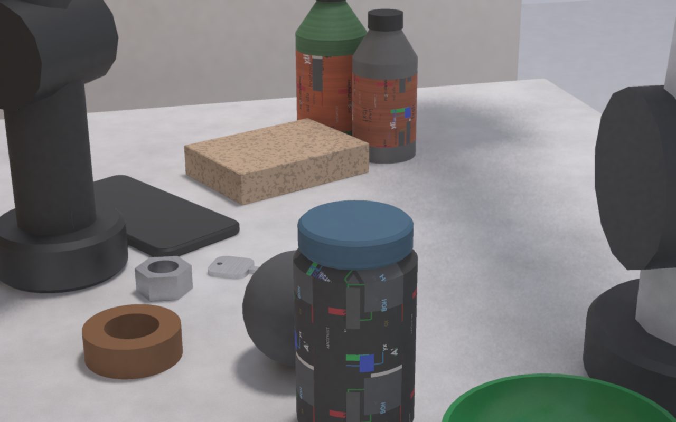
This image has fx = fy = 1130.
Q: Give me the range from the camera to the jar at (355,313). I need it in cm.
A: 53.9 centimetres
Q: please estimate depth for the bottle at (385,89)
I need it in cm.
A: 95.1 centimetres
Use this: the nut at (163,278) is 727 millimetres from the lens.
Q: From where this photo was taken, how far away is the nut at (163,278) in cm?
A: 72.7 centimetres
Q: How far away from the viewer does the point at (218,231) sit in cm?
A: 81.9 centimetres
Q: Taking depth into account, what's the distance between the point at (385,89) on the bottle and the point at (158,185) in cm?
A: 20.5 centimetres
